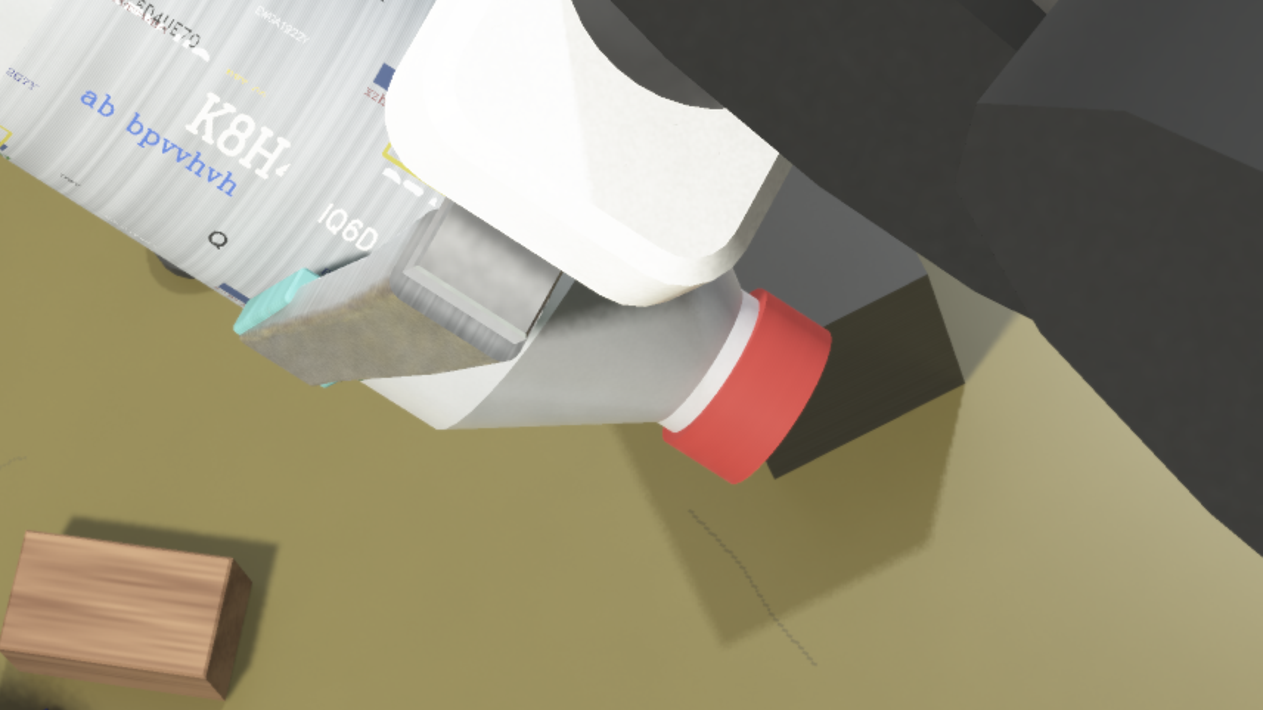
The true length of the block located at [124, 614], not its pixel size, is 2 inches.
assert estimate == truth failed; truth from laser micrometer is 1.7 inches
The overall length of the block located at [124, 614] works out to 1.7 inches.
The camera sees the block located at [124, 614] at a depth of 36.9 inches.
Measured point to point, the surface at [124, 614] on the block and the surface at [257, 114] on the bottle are 11.6 inches apart.
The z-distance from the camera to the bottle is 25.8 inches.
